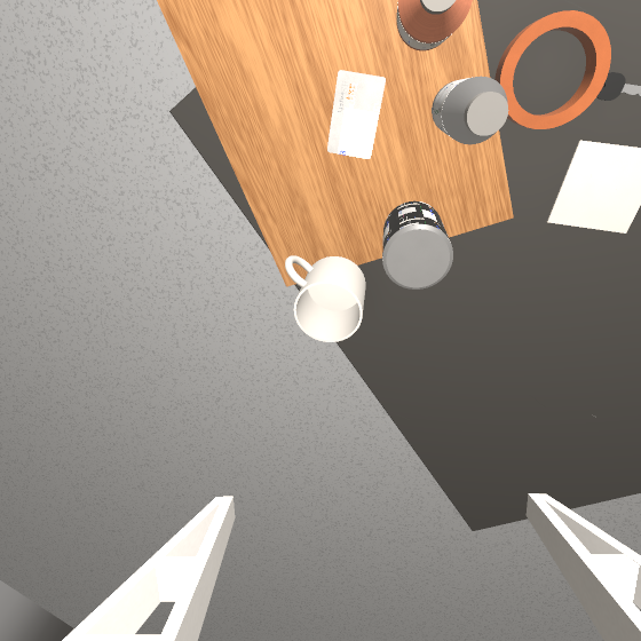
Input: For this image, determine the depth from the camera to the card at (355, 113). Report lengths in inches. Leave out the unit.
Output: 18.2
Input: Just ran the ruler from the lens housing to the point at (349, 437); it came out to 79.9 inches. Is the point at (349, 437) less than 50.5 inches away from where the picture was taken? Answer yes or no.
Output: no
